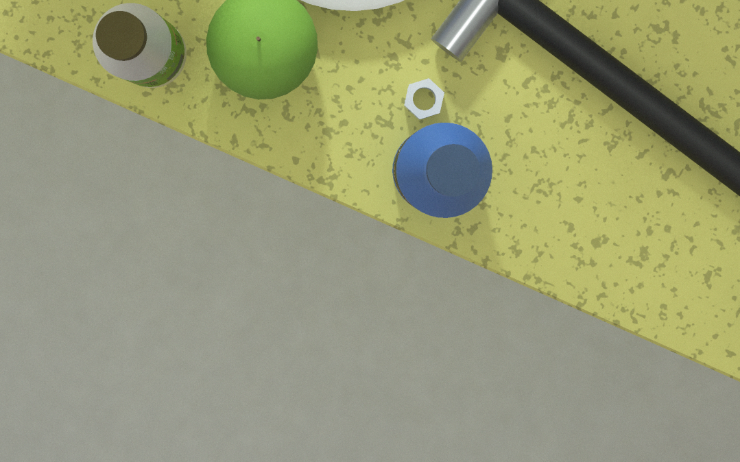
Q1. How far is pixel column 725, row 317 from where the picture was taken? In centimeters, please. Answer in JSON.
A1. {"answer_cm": 113.7}

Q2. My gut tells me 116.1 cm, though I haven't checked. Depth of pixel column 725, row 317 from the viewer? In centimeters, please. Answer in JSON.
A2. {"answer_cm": 113.7}

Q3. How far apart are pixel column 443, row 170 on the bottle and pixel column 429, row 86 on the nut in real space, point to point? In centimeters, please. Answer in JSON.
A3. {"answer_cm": 22.5}

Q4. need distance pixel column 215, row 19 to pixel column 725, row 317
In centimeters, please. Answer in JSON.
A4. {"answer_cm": 42}

